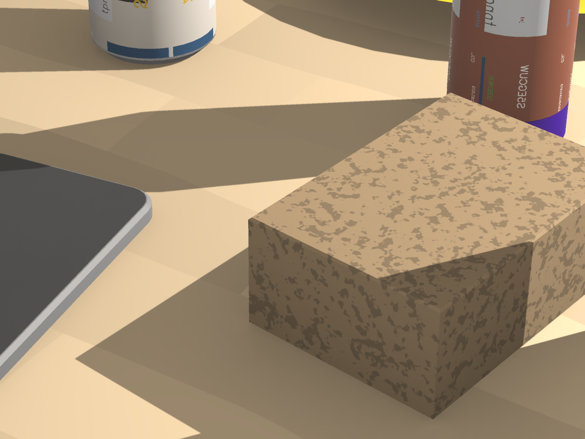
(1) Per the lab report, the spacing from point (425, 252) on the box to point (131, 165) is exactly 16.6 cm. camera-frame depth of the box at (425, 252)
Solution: 54.4 cm
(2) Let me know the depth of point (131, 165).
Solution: 66.9 cm
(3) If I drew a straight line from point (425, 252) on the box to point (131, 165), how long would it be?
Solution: 16.6 cm
